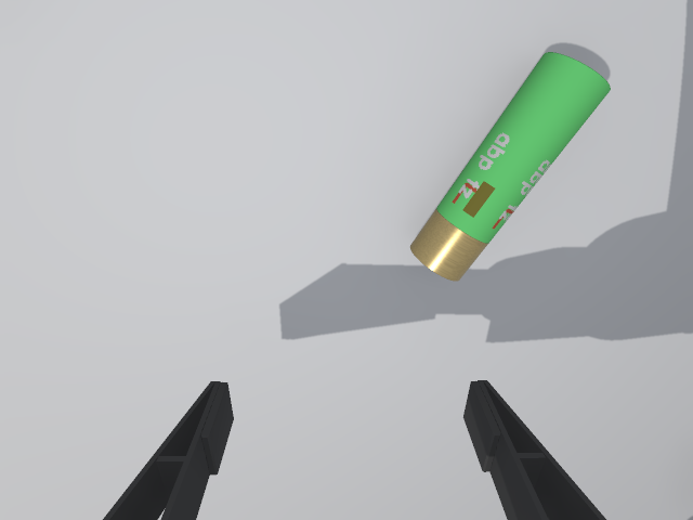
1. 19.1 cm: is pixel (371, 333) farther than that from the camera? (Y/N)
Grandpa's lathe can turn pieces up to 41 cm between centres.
N
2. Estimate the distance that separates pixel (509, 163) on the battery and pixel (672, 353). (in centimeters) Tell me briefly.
It comes to 13 cm.
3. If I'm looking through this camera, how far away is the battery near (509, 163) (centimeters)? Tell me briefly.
About 11.1 cm.
